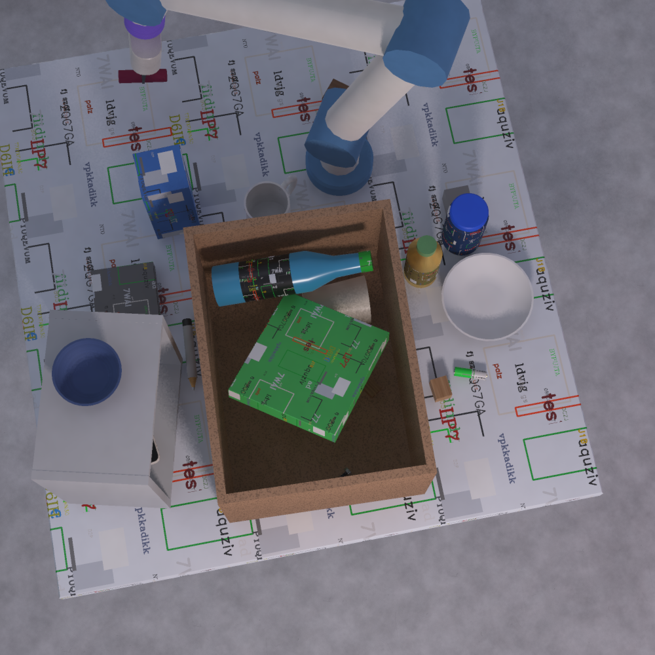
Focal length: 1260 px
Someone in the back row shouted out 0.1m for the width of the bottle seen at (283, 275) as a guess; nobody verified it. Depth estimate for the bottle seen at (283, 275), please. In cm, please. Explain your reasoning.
Physical size ≈ 5.9 cm
Endpoints: (289, 254), (296, 294)
Apparent size = sqrt((296 - 289)^2 + (294 - 254)^2) = 41 px
Depth = focal length * physical size / apparent size = 1260 * 5.9 / 41 = 181.3 cm
